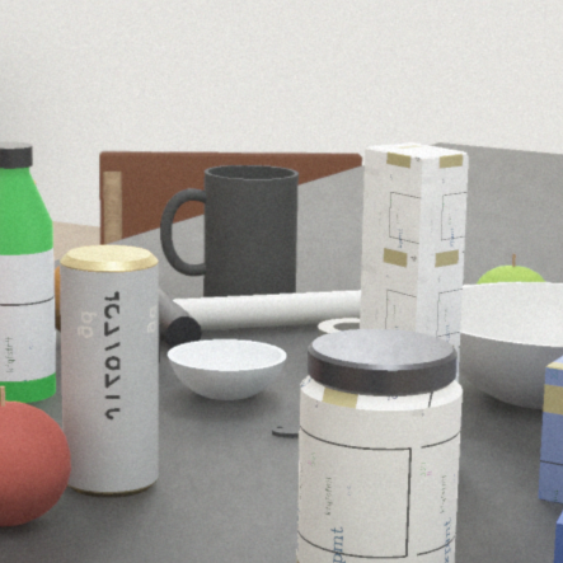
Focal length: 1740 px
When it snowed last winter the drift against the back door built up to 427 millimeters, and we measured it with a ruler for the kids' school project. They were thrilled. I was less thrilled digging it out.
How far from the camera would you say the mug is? Maybe 1400 millimeters.
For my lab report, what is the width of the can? Probably around 52 millimeters.
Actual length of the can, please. Around 139 millimeters long.
